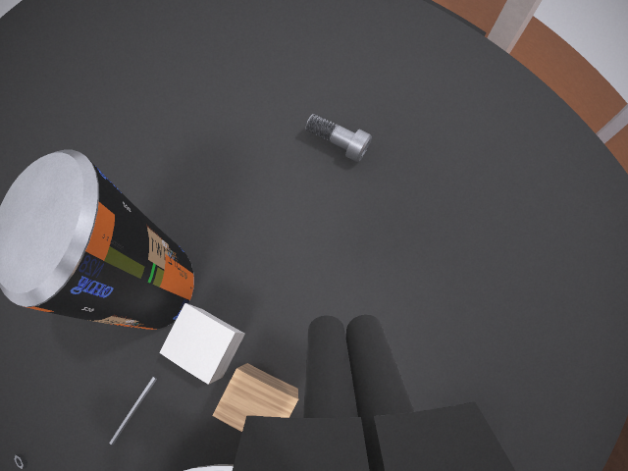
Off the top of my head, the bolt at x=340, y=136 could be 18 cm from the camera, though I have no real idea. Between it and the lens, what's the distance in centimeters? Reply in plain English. Estimated at 21.9 cm.
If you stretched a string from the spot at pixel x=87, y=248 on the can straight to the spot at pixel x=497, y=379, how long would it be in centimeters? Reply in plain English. Estimated: 26.1 cm.
